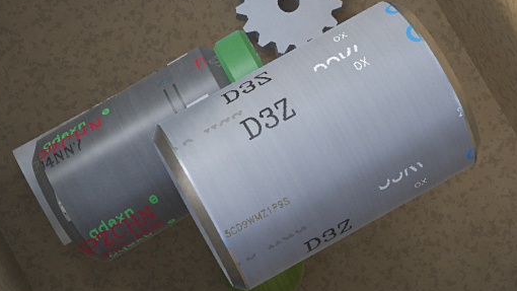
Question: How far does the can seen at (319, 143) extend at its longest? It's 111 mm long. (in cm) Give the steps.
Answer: True size ~ 11.1 cm (as stated)
Answer: 11.1 cm
